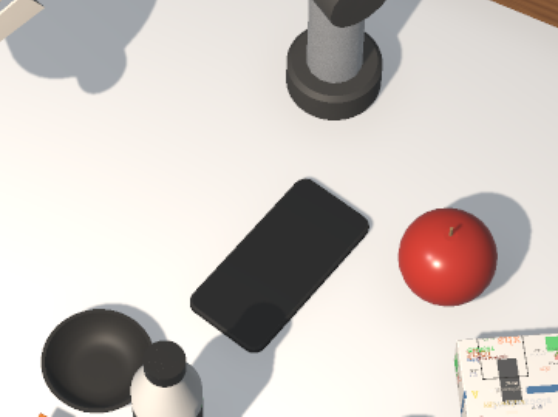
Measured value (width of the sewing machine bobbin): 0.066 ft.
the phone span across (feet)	0.2
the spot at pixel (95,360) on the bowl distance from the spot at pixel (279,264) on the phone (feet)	0.5
